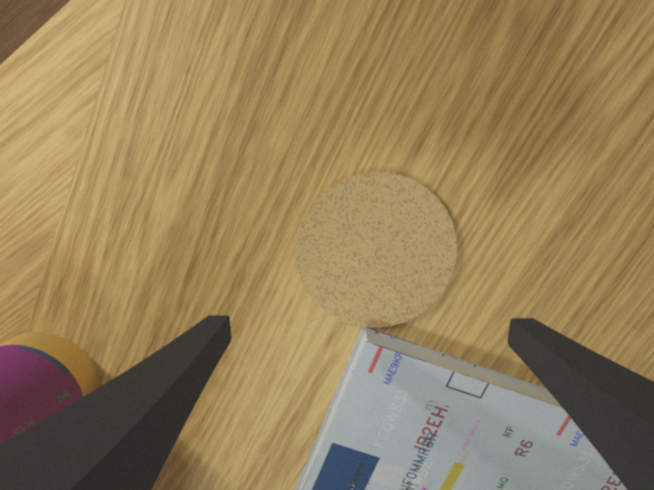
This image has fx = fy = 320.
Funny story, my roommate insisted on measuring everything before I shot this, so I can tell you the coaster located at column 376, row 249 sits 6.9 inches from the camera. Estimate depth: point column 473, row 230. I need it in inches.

6.9 inches.

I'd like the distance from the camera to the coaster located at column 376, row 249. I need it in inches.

6.9 inches.

